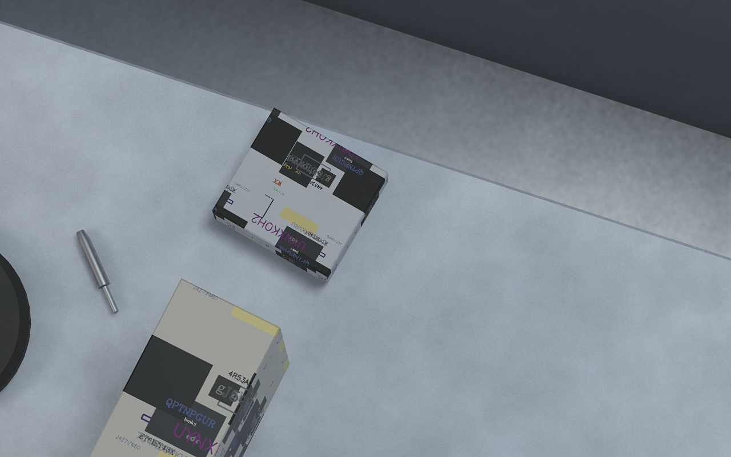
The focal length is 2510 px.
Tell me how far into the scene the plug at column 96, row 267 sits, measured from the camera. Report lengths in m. 1.51
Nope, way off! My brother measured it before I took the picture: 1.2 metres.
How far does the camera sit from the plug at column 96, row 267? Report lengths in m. 1.2
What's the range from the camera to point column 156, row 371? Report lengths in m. 1.06
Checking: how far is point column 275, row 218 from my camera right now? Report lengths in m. 1.19
